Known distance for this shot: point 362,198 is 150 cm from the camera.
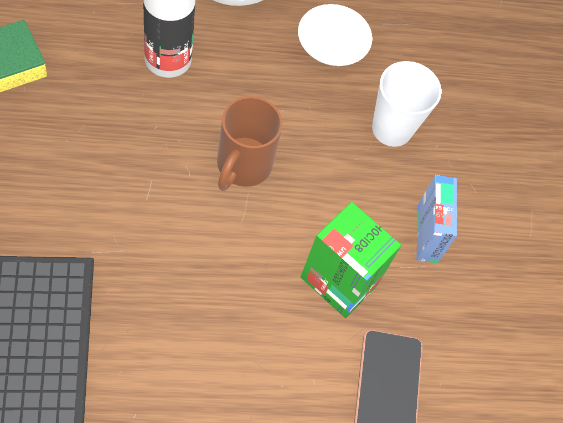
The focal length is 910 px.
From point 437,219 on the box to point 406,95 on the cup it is 26.1 cm.
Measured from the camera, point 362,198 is 150 cm away.
